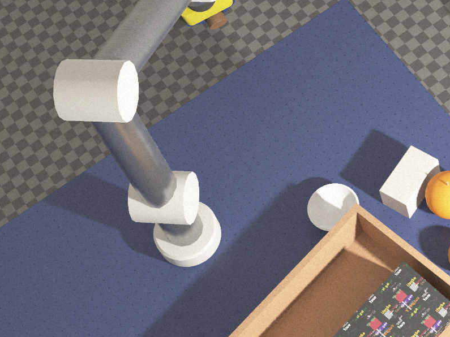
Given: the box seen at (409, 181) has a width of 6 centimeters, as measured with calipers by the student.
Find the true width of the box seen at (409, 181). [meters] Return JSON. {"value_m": 0.06}
